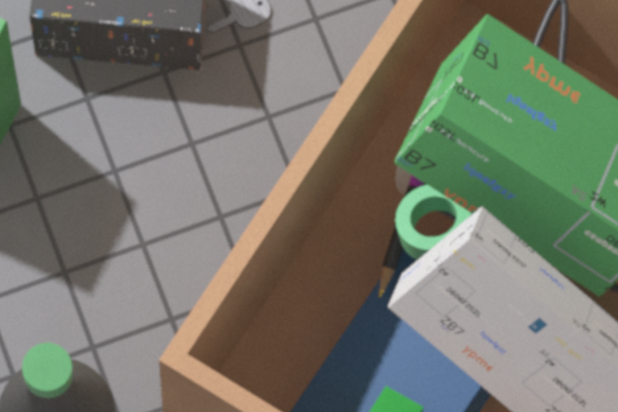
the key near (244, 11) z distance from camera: 7.5 feet
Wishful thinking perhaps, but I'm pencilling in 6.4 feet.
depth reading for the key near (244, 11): 7.5 feet
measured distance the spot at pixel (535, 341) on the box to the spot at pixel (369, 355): 0.6 feet
